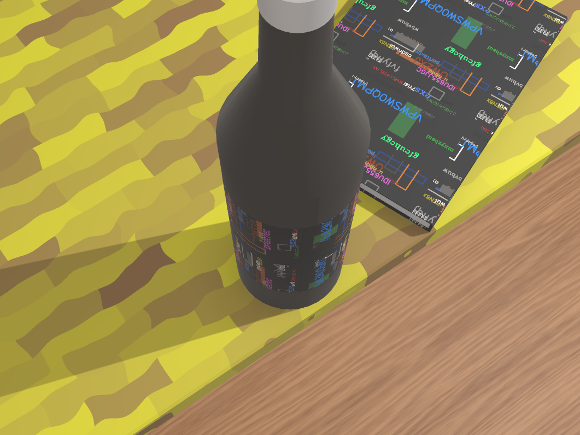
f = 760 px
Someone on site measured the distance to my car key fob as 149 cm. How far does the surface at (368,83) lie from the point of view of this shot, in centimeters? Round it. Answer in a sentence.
The range from the camera to the surface at (368,83) is 59 cm.
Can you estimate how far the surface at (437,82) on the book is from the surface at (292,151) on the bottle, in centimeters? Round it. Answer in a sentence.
The 3D distance between the surface at (292,151) on the bottle and the surface at (437,82) on the book comes to 28 cm.
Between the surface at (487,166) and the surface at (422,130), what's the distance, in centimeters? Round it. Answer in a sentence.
From the surface at (487,166) to the surface at (422,130) it is 6 cm.
